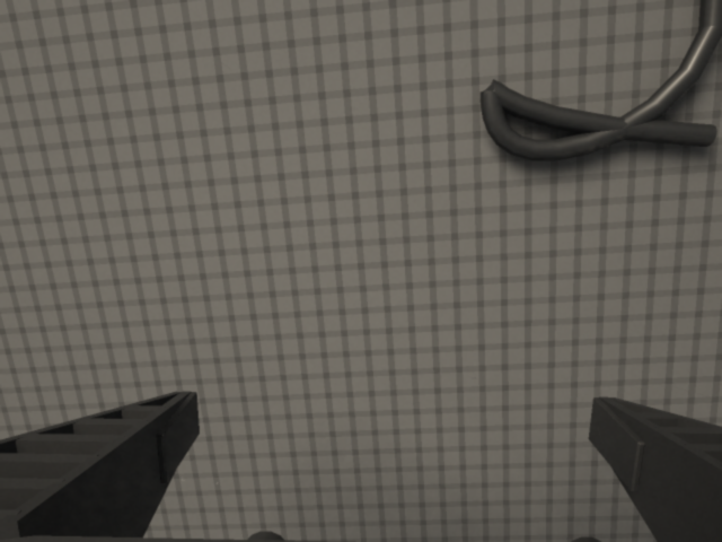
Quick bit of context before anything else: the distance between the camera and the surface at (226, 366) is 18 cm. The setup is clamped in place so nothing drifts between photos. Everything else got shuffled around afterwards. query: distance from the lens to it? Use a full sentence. Seen from the camera, the surface at (226, 366) lies at a depth of 18 cm.
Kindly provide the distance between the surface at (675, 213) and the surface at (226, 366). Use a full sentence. The Euclidean distance from the surface at (675, 213) to the surface at (226, 366) measures 16.9 cm.
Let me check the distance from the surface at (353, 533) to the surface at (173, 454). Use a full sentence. The direct distance between the surface at (353, 533) and the surface at (173, 454) works out to 12.5 cm.
